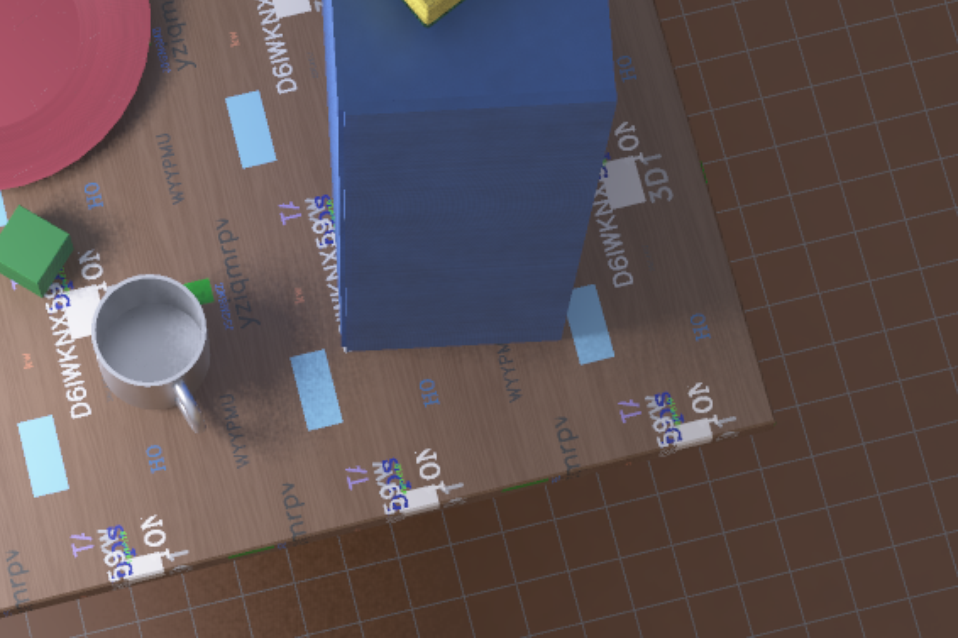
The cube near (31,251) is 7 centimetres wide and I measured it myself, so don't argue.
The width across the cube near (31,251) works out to 7 centimetres.
